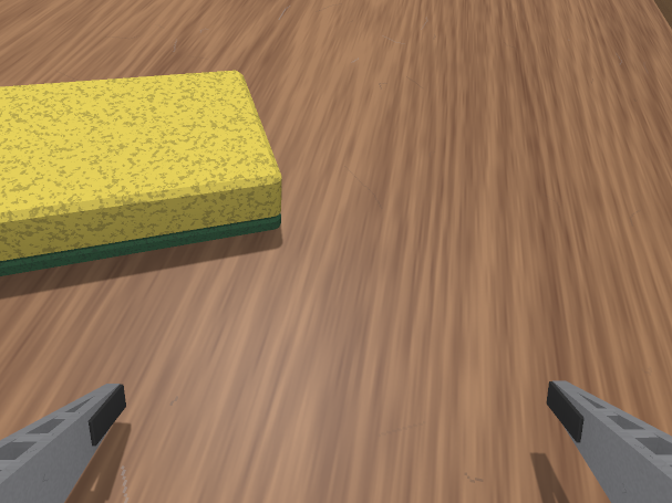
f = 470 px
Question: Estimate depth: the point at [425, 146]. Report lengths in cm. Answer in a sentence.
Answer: The camera is 21.7cm from the point at [425, 146].

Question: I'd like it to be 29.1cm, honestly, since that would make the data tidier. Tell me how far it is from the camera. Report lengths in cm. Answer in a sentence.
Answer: The point at [425, 146] sits about 21.7cm away.

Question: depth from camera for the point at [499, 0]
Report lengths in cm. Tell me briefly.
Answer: Estimated at 33.8cm.

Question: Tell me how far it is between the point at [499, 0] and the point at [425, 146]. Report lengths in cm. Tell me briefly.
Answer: About 19.5cm apart.

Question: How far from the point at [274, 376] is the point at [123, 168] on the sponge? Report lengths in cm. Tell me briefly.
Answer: 8.1cm

